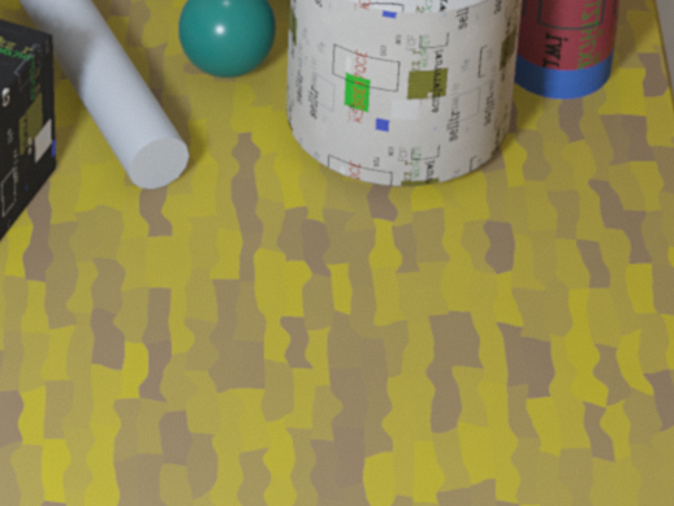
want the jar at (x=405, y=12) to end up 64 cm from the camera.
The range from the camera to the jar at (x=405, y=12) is 113.9 cm.
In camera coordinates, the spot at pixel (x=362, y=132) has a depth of 118.2 cm.
